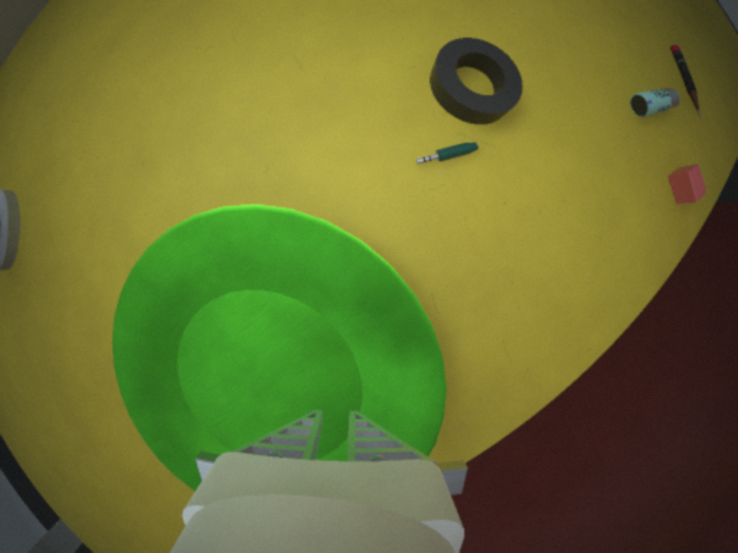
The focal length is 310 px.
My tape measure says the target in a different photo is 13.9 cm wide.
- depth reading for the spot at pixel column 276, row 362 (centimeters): 18.1
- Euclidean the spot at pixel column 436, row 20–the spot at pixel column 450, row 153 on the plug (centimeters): 10.9
